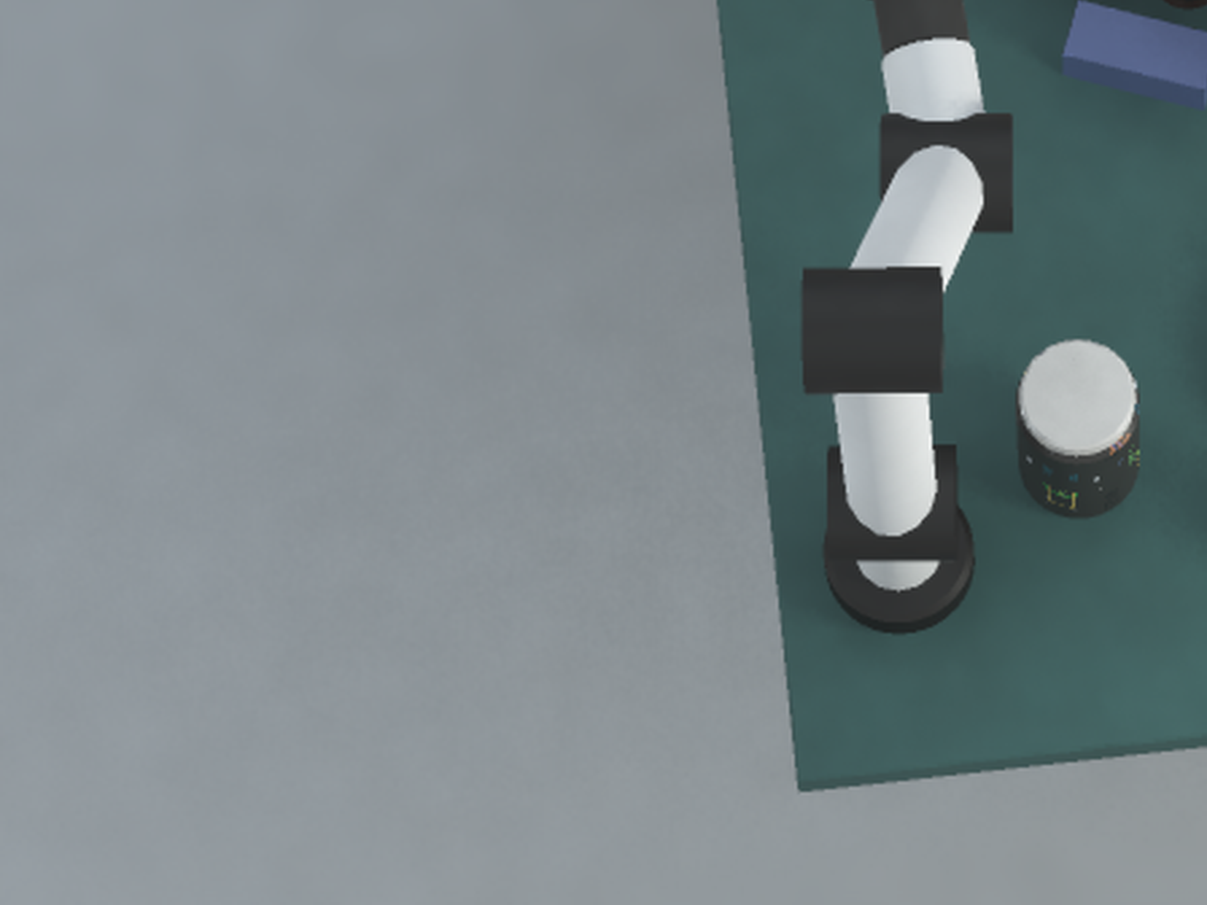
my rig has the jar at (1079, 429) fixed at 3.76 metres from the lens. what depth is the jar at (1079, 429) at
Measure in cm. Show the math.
Distance = 376.0 cm (from the question)
No estimate is needed, so the answer is 376.0 cm.
